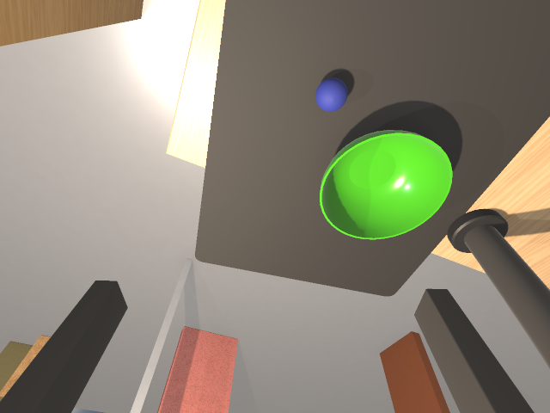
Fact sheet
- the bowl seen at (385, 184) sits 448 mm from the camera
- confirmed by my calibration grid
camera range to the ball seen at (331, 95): 334 mm
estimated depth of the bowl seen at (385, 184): 448 mm
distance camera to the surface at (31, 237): 1609 mm
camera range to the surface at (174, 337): 2261 mm
